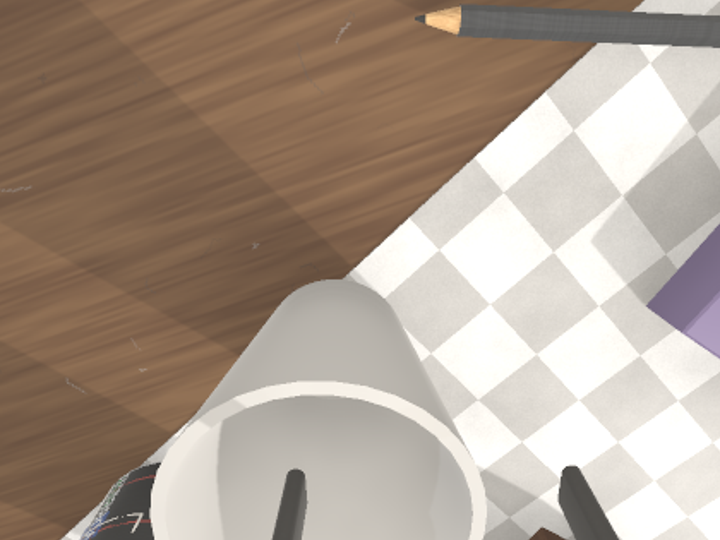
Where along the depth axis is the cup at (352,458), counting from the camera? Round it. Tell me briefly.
0.16 m.
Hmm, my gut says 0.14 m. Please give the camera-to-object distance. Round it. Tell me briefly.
Close to 0.16 m.
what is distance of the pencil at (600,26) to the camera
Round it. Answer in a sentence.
I'd estimate 0.15 m.
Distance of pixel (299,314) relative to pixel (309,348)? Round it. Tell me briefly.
Straight line: 0.03 m.
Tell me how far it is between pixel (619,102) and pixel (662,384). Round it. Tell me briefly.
Estimated: 0.11 m.
